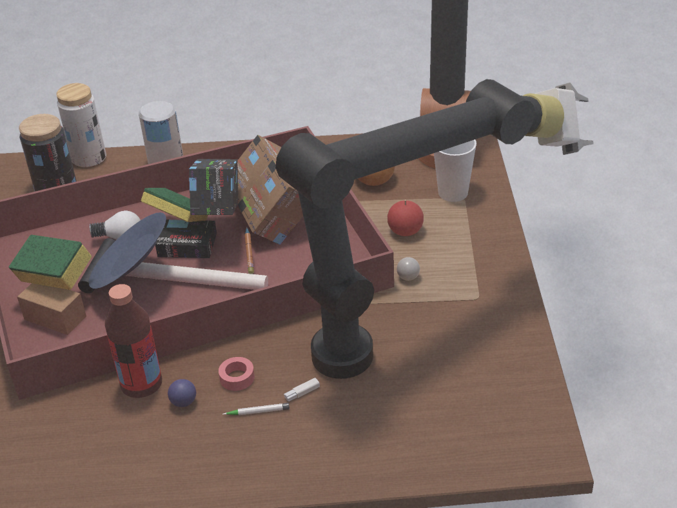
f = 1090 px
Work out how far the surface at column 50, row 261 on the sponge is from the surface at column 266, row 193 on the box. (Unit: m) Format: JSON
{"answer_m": 0.37}
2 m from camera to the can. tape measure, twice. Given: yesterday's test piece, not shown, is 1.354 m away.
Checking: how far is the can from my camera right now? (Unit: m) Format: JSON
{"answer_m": 2}
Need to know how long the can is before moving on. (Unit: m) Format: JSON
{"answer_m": 0.11}
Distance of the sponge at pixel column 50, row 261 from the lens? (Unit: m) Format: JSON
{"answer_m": 1.71}
